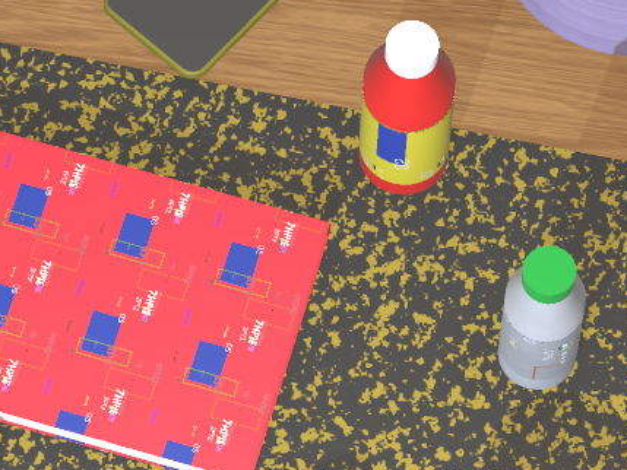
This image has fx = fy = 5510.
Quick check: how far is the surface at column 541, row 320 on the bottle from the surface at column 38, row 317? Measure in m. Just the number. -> 0.3
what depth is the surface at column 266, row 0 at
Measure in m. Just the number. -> 3.25
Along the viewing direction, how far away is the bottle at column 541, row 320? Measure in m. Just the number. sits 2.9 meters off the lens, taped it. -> 2.9
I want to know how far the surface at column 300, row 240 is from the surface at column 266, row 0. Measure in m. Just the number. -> 0.15
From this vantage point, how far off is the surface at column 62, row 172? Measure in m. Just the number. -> 3.01
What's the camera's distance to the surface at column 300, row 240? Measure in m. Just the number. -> 3
